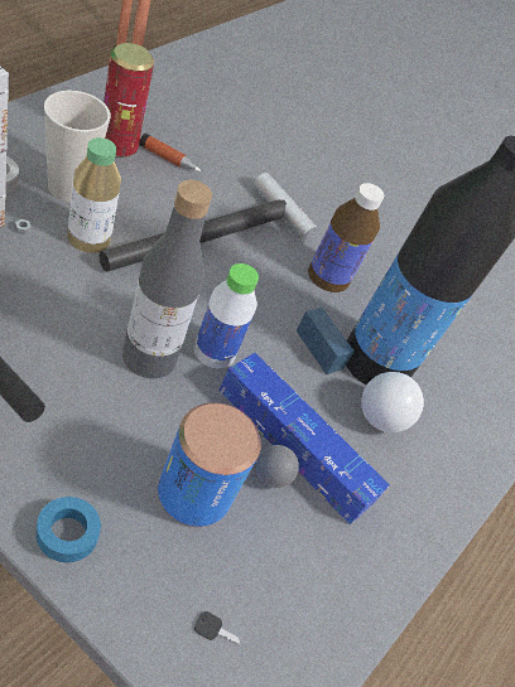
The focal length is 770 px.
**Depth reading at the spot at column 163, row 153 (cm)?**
about 104.4 cm

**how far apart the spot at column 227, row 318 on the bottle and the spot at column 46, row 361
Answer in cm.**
about 19.5 cm

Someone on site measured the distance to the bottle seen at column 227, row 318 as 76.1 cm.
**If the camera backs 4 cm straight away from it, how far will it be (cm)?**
80.1 cm

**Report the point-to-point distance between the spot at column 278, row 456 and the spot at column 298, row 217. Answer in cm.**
about 37.1 cm

